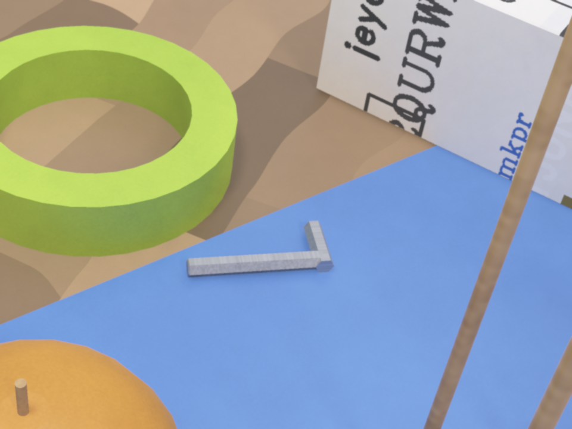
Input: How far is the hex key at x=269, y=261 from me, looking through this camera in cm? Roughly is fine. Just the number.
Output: 36
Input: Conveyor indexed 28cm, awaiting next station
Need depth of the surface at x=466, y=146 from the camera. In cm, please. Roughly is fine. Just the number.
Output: 42
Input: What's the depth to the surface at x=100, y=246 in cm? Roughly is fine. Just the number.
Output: 36
